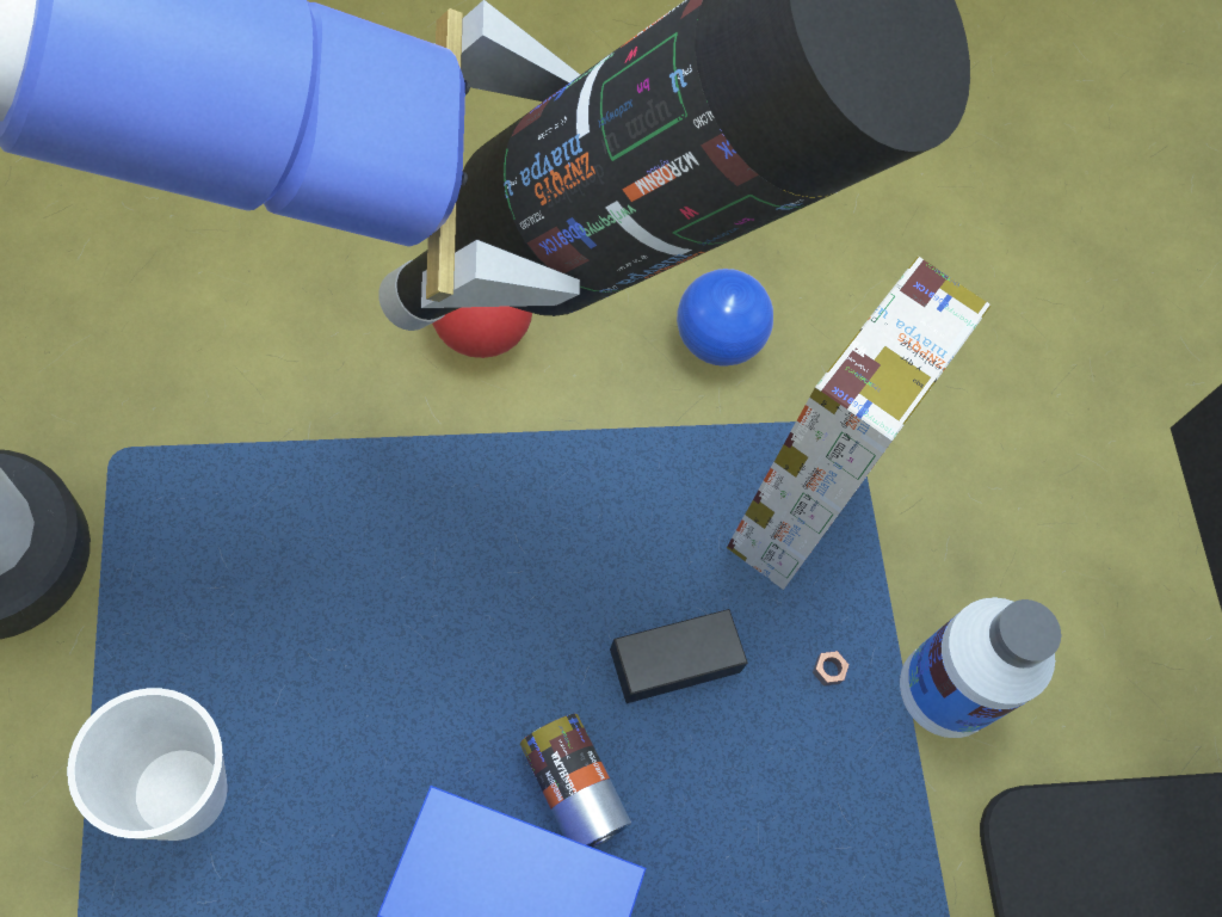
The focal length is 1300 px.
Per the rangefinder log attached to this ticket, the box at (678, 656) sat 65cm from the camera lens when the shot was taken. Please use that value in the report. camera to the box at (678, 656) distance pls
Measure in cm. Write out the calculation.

Distance = 65.0 cm (your figure)
So the depth is 65.0 cm.
